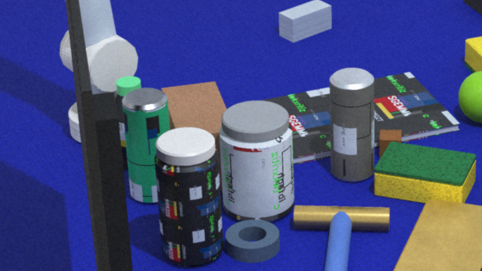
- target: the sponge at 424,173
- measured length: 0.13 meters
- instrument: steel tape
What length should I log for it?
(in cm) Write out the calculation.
Actual span = 13.0 cm (as stated)
No estimate is needed, so the answer is 13.0 cm.
